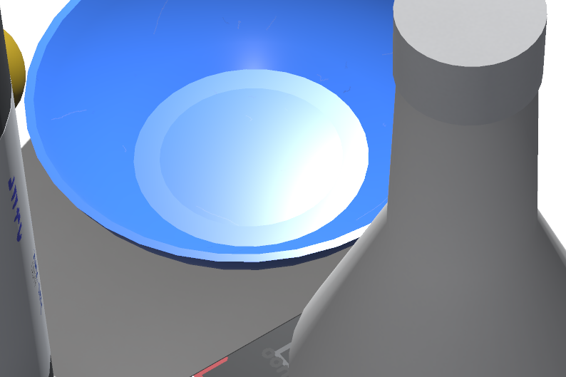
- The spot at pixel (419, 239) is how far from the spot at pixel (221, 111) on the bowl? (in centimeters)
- The Euclidean distance from the spot at pixel (221, 111) on the bowl to the spot at pixel (419, 239) measures 35.5 cm.
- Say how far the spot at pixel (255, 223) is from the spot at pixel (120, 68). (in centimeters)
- The direct distance between the spot at pixel (255, 223) and the spot at pixel (120, 68) works out to 7.5 cm.
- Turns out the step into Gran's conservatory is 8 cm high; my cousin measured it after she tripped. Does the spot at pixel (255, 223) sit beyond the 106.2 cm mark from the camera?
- no
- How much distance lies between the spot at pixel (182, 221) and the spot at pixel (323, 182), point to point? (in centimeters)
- The 3D distance between the spot at pixel (182, 221) and the spot at pixel (323, 182) comes to 4.8 cm.
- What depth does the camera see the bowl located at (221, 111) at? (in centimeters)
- In camera coordinates, the bowl located at (221, 111) has a depth of 92.8 cm.
